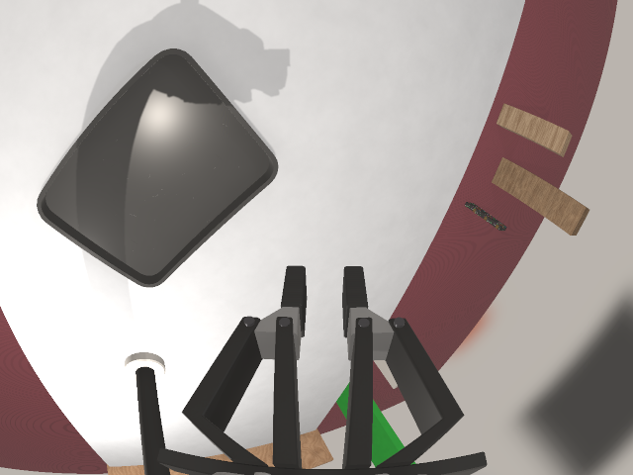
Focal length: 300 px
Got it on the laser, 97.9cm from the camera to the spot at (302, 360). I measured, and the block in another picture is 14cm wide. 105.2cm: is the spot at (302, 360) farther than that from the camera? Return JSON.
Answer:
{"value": false}
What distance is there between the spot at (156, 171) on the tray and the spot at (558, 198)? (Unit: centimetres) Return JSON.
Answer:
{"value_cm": 315.7}
